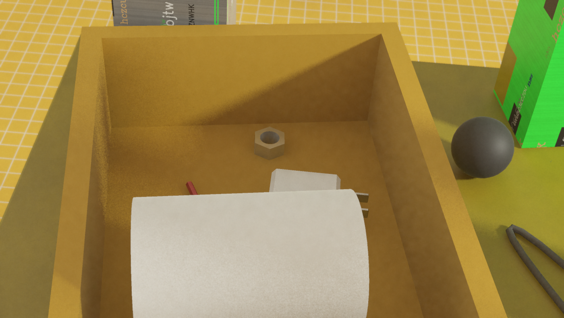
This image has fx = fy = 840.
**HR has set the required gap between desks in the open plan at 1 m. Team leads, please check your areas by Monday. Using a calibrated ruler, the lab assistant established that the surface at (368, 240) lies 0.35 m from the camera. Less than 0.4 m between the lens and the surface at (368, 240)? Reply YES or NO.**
YES

